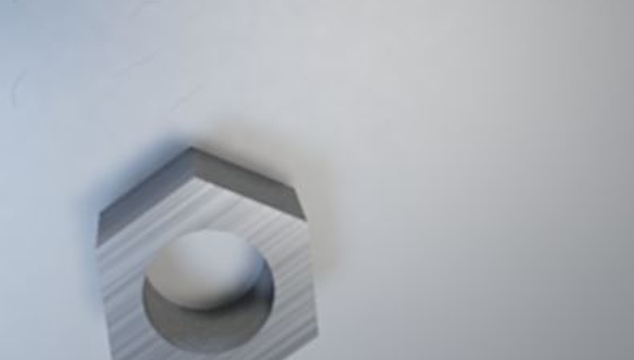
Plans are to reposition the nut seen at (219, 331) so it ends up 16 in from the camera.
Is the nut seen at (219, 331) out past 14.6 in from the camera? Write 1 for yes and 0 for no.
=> 0
